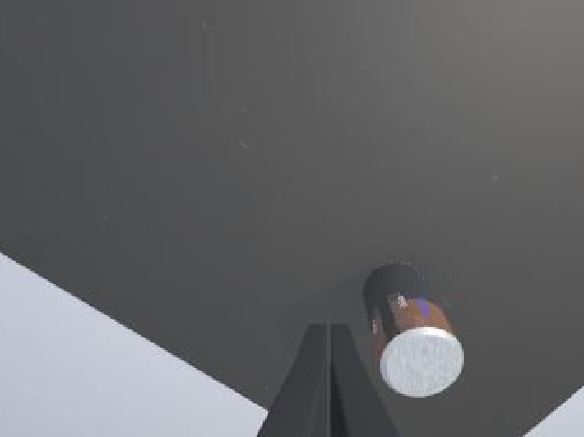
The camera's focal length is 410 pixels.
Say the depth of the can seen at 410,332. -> 30.5 cm
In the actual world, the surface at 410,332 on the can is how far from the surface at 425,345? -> 1.6 cm
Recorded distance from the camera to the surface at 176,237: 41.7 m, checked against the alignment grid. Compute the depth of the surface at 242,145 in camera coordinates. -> 38.4 cm
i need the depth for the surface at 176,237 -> 41.7 m can't be right. It looks like about 41.7 cm.
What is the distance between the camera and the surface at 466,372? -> 45.9 cm
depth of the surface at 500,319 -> 43.4 cm
